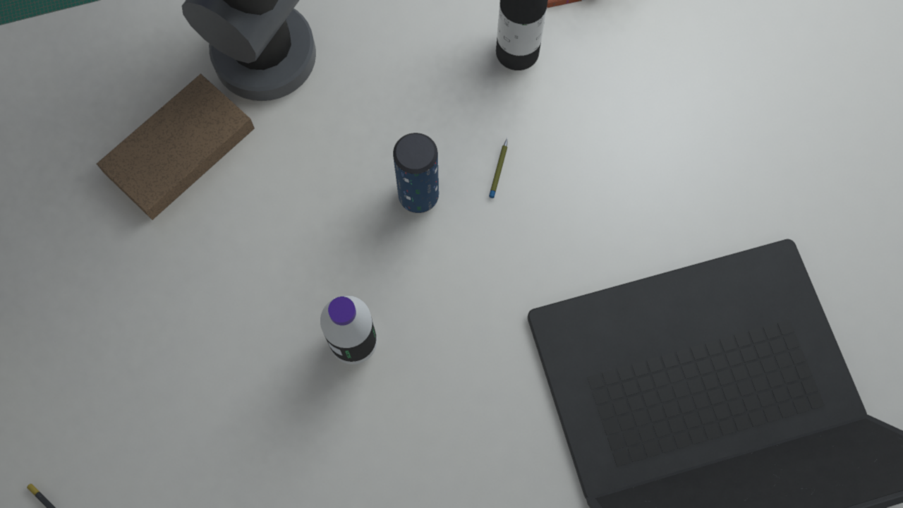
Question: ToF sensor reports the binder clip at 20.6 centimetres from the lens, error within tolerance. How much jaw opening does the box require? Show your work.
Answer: Depth: about 128.4 cm
Opposite edges: (150, 116), (202, 174)
Apparent size = sqrt((202 - 150)^2 + (174 - 116)^2) = 78 px
Focal length: about 990 px
Physical size = depth * apparent size / focal length = 128.4 * 78 / 990 = 10.1 cm
